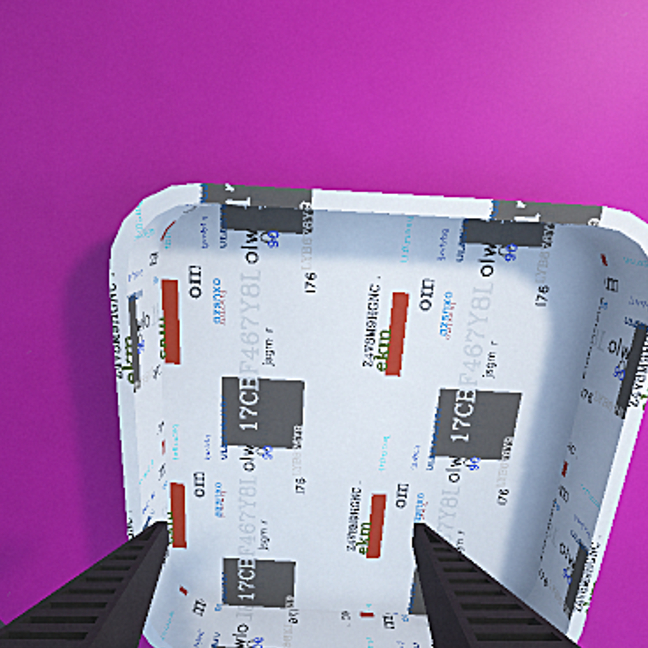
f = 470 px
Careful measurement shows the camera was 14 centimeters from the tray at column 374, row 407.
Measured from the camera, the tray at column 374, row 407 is 14 centimeters away.
